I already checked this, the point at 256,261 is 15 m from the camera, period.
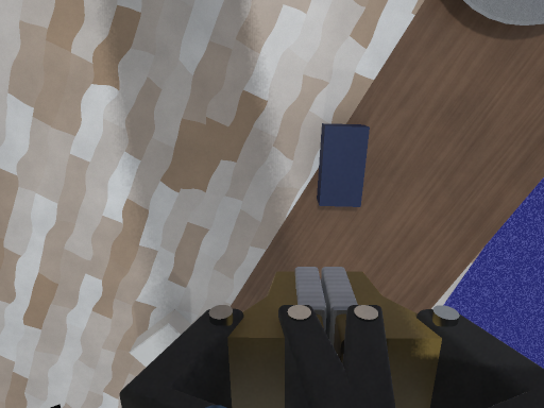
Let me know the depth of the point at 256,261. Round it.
15 m can't be right. It looks like about 15 inches.
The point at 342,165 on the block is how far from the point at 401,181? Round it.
3 inches
